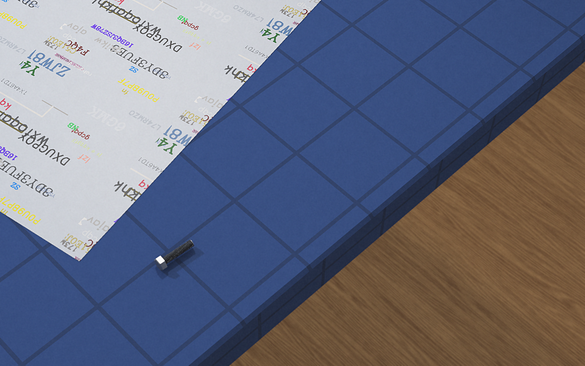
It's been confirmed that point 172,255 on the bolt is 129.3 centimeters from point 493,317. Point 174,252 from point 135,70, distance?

~15.2 centimeters

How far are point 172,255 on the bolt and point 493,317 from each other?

129.3 centimeters

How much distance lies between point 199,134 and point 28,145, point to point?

~10.9 centimeters

